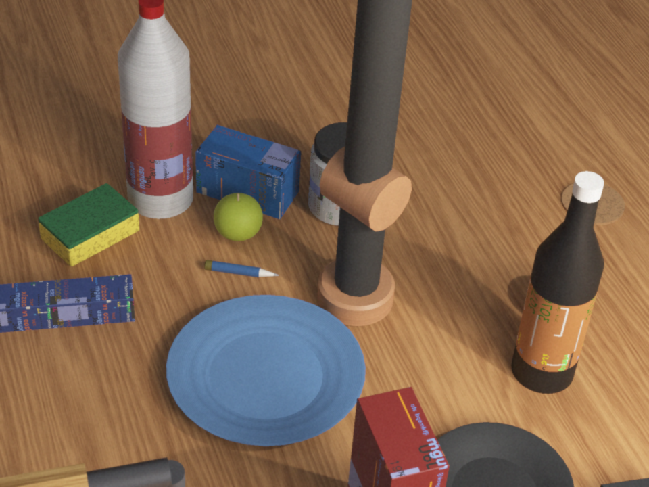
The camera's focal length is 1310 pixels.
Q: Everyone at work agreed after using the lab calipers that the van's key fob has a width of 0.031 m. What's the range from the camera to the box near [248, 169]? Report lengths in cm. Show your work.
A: Real size ≈ 7.8 cm
Endpoints: (240, 192), (258, 137)
Size in pixels = √((258 − 240)² + (192 − 137)²) = 58 px
Depth = focal length × real size / size in pixels = 1310 × 7.8 / 58 = 176.2 cm
